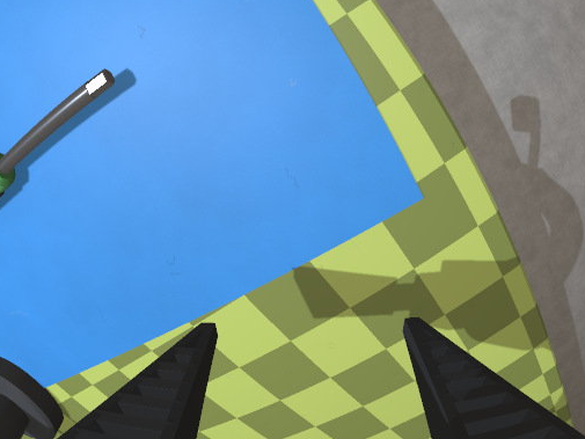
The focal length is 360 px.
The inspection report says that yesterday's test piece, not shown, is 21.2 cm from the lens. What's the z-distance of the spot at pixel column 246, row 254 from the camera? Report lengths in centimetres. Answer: 16.5
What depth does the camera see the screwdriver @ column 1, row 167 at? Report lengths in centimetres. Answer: 13.6
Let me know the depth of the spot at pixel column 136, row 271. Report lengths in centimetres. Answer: 17.1
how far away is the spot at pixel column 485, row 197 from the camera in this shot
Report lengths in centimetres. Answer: 15.1
